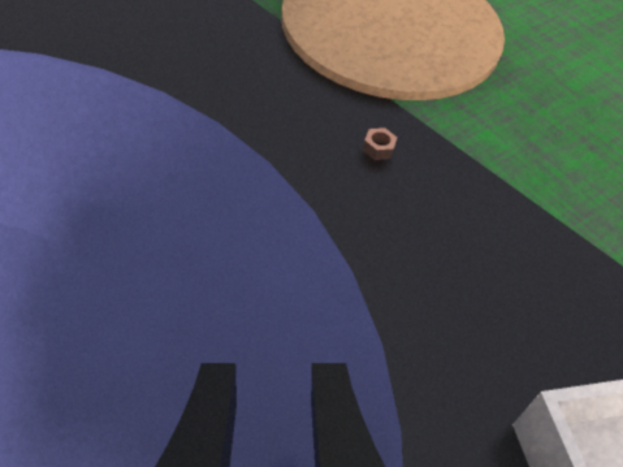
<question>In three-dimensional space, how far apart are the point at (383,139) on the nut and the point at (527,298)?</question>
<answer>Roughly 7 cm.</answer>
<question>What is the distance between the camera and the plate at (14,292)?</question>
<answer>Roughly 18.1 cm.</answer>
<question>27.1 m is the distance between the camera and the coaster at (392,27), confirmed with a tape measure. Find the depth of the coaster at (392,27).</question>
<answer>I think there's been a mix-up: it looks like 27.1 cm, not 27.1 m.</answer>
